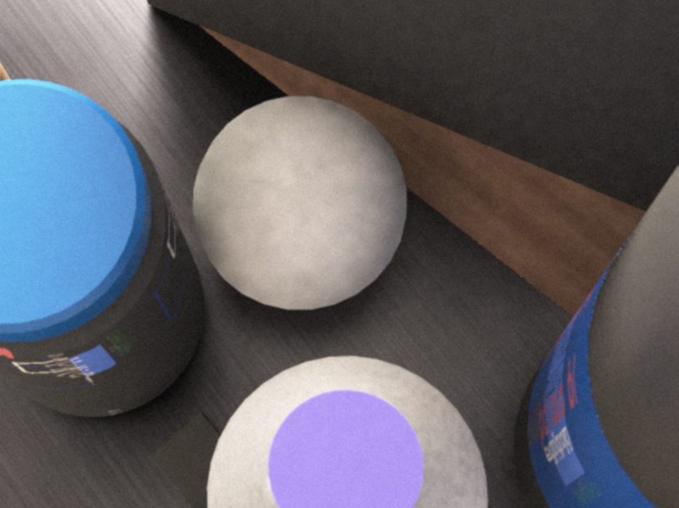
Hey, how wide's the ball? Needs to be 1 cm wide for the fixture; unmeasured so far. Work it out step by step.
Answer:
Distance ≈ 45.0 cm
Endpoints: (193, 203), (406, 203)
Span in pixels = 406 - 193 = 213 px
Focal length ≈ 1480 px
True span = distance × span in pixels / focal length = 45.0 × 213 / 1480 = 6.5 cm
